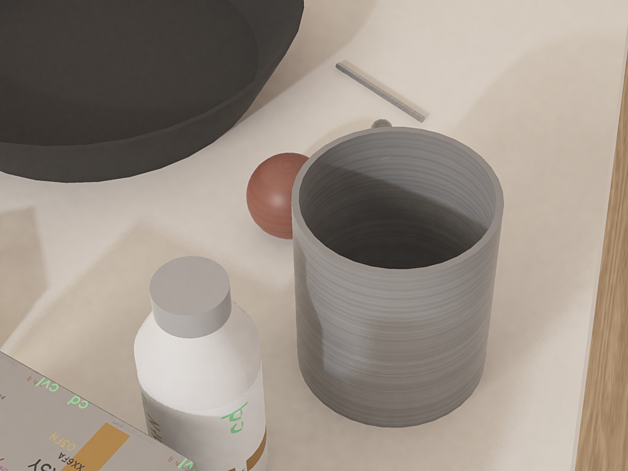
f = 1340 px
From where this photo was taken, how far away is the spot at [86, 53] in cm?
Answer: 77
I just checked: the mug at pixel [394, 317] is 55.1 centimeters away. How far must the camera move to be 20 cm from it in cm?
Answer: 35.1
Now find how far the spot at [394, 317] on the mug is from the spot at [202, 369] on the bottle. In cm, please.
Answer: 8.5
